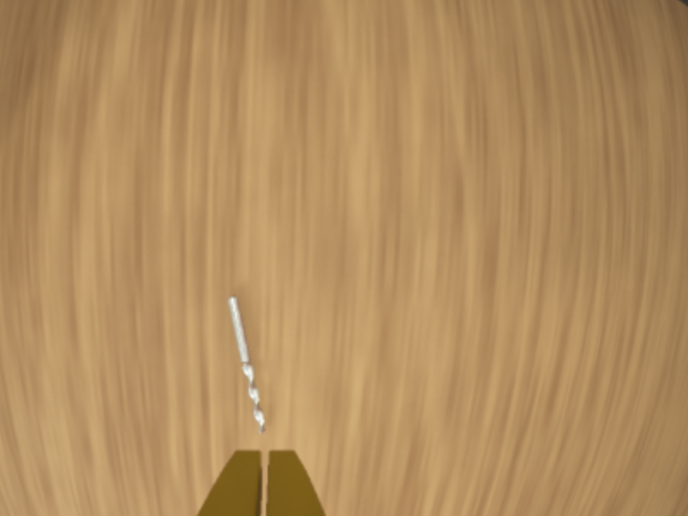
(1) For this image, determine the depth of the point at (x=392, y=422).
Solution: Around 6.8 inches.
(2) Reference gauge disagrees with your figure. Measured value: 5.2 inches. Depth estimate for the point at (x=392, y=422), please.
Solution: It's 5.2 inches, as stated.
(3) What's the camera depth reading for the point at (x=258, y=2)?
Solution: 4.6 inches from the camera.
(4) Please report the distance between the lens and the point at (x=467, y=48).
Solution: That's 5 inches.
